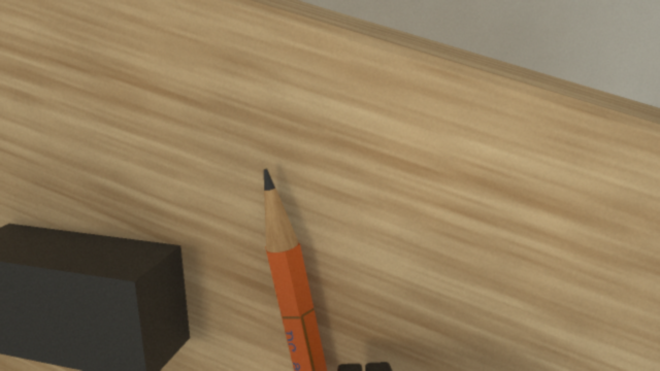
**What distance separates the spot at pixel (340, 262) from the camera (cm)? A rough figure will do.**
17 cm

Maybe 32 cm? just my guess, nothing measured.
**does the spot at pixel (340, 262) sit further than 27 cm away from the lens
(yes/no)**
No

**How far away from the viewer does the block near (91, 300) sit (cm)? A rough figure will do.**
17 cm

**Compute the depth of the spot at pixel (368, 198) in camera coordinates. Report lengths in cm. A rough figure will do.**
17 cm

